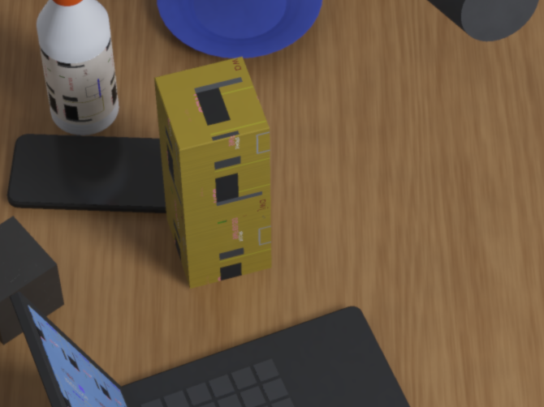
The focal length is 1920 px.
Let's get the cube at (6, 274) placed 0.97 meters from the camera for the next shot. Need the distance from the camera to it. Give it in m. I'd say 1.52 meters.
